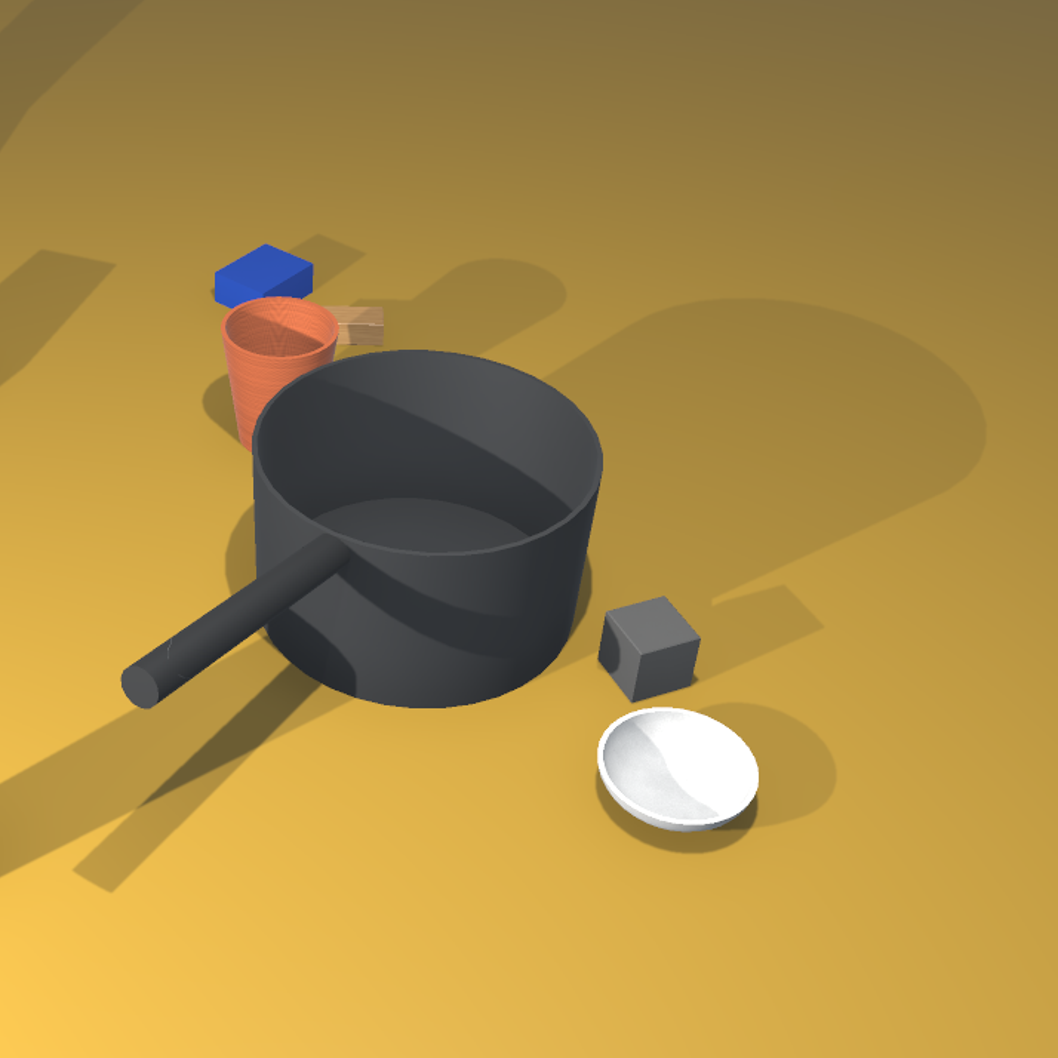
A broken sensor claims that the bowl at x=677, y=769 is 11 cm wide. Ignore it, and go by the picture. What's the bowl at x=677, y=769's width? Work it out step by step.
Depth ≈ 88.9 cm
Opposite edges: (599, 769), (756, 769)
Span in the image = 756 - 599 = 157 px
Focal length ≈ 1660 px
Actual span = depth * span in the image / focal length = 88.9 * 157 / 1660 = 8.4 cm
